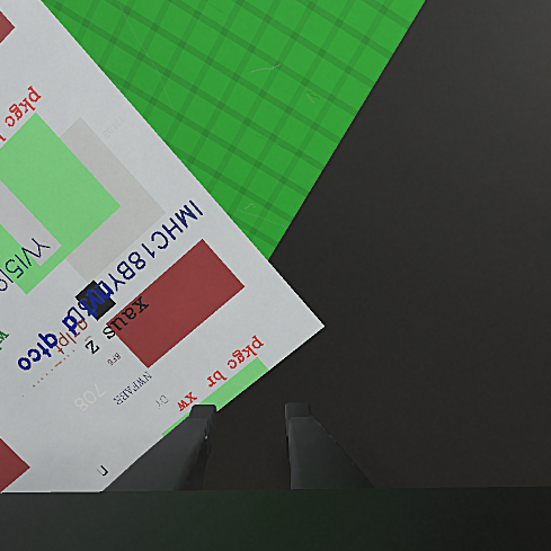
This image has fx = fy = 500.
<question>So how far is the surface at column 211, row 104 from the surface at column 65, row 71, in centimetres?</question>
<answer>5.4 centimetres or so.</answer>
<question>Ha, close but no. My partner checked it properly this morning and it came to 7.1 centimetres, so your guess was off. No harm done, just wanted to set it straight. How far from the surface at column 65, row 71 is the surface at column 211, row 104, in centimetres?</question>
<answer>I get 7.1 centimetres.</answer>
